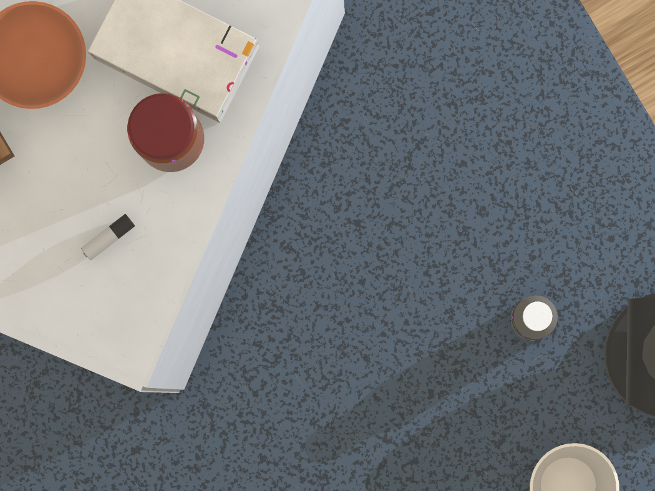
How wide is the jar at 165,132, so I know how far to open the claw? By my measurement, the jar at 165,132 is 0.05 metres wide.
0.05 metres.
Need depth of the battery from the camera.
2.33 metres.
